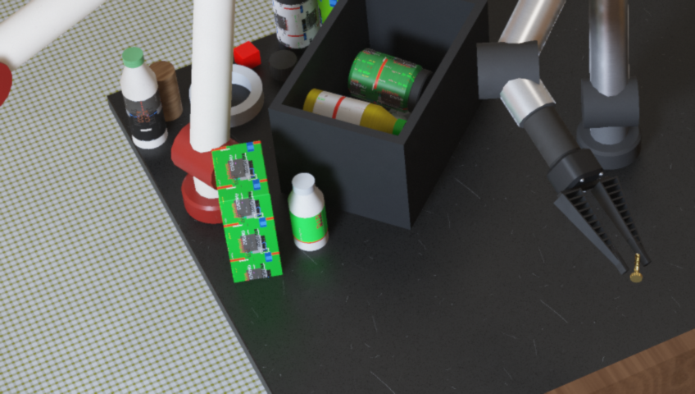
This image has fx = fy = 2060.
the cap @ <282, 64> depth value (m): 3.1
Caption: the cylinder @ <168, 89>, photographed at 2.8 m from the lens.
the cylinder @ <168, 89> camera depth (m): 2.8
